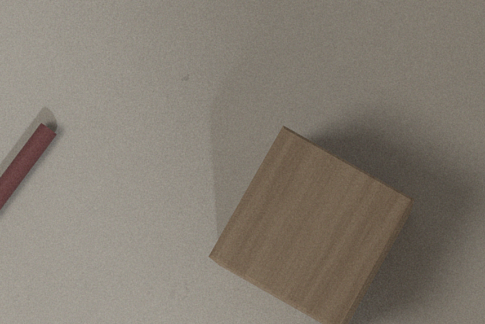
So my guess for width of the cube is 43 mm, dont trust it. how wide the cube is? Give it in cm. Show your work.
Distance from the camera ≈ 46.7 cm
Endpoints: (245, 191), (379, 267)
Size in pixels = √((379 − 245)² + (267 − 191)²) = 154 px
Focal length ≈ 1890 px
True size = distance from the camera × size in pixels / focal length = 46.7 × 154 / 1890 = 3.8 cm
